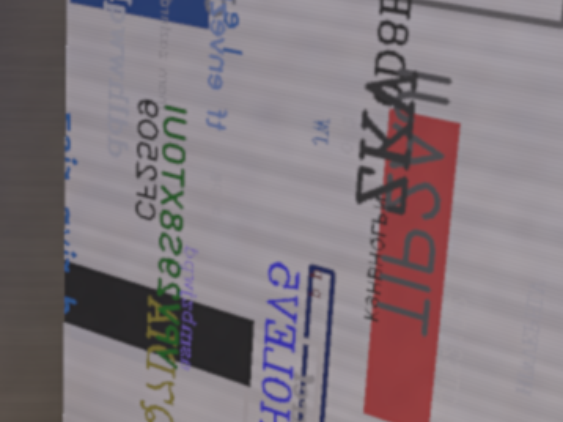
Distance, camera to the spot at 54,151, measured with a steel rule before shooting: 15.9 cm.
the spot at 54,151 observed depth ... 15.9 cm
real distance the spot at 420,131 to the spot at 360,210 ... 0.9 cm
